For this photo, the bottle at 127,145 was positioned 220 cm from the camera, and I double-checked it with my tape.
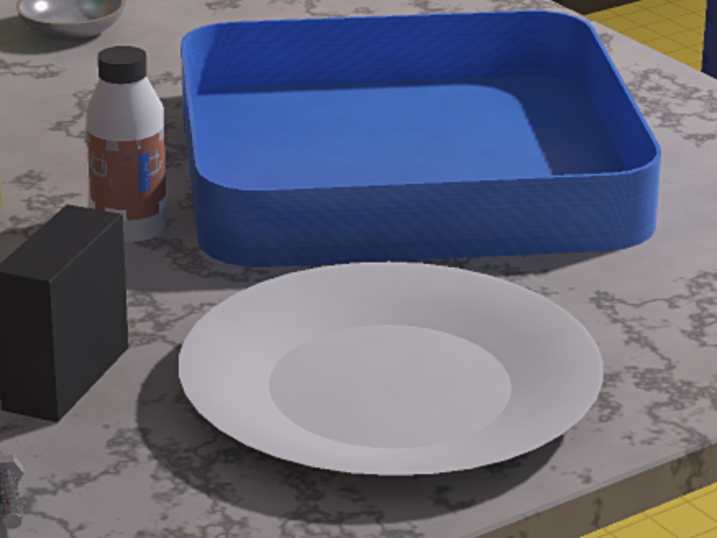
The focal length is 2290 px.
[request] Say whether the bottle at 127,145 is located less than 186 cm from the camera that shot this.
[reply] no
